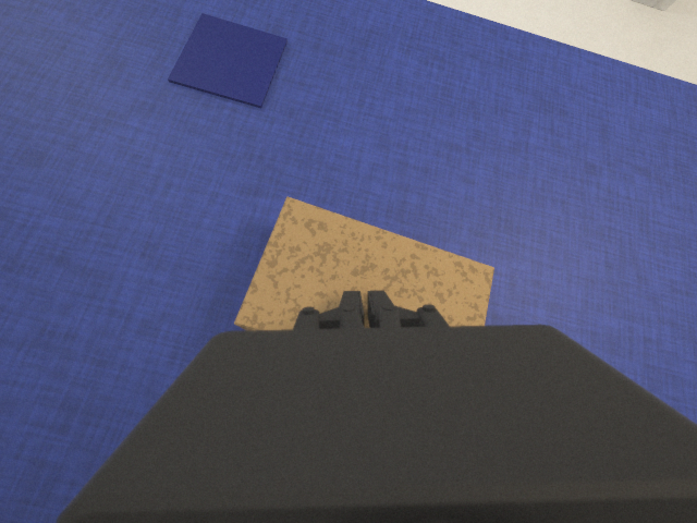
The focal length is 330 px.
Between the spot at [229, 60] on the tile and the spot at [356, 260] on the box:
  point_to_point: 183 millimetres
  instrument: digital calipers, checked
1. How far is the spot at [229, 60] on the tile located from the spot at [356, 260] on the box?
183 millimetres
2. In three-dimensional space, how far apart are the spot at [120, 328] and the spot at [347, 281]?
128 millimetres
